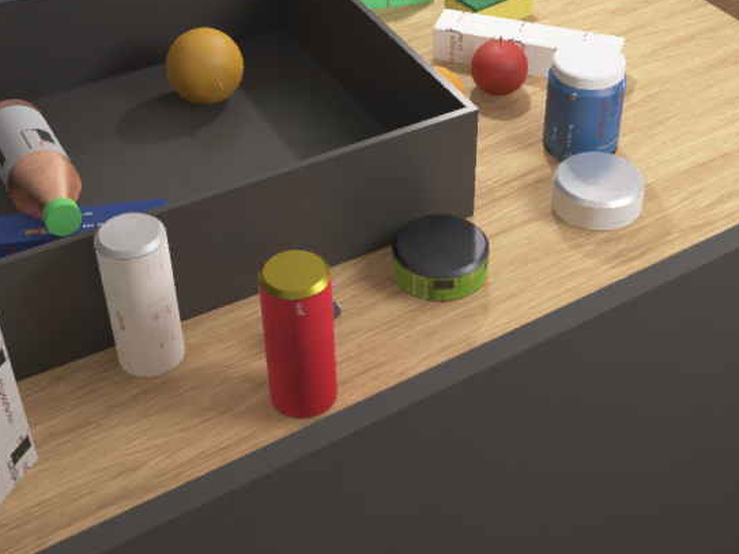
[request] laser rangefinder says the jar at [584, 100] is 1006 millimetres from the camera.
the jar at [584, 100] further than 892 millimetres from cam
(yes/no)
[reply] Yes.
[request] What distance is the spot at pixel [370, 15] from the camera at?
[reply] About 1048 millimetres.
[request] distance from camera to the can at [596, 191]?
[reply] About 981 millimetres.
